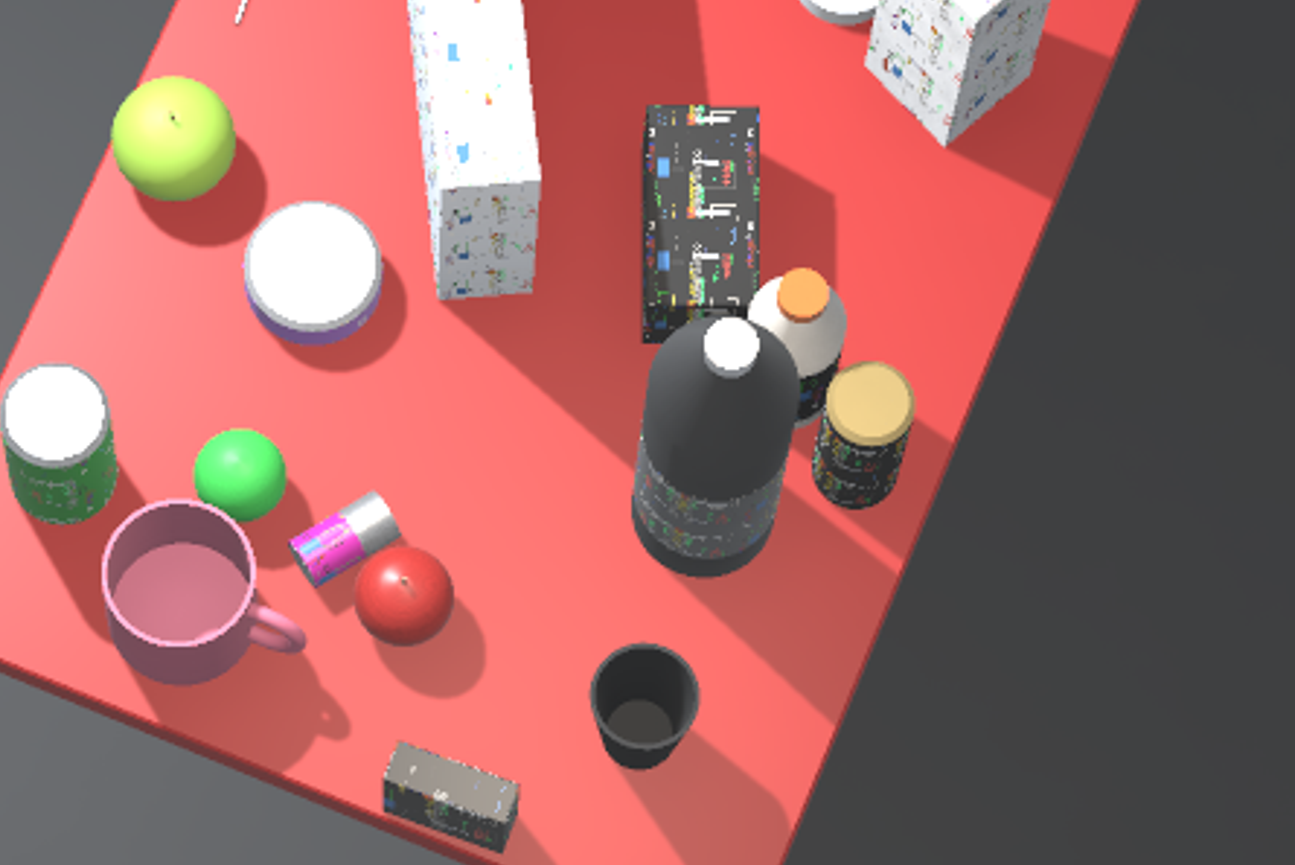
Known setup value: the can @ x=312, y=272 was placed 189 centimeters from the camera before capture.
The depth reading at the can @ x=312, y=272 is 189 centimeters.
